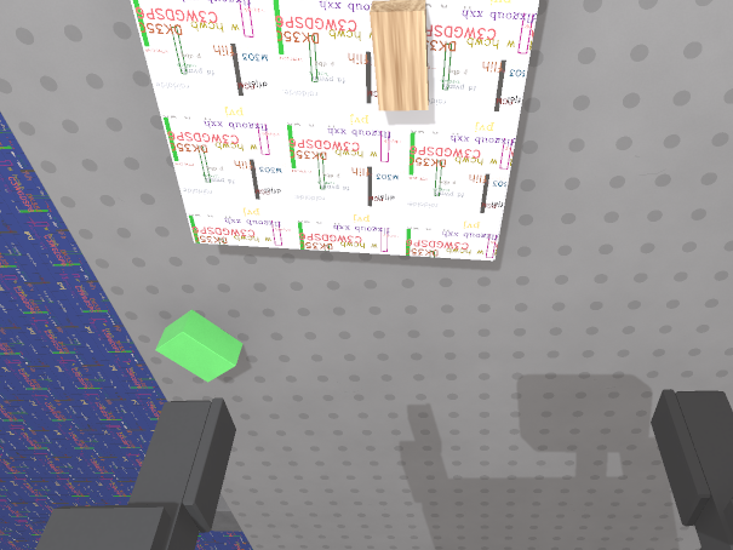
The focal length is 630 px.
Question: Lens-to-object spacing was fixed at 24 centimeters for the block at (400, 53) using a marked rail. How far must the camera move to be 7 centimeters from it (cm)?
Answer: 17 centimeters

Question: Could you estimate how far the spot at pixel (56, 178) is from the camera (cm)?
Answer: about 34.4 centimeters

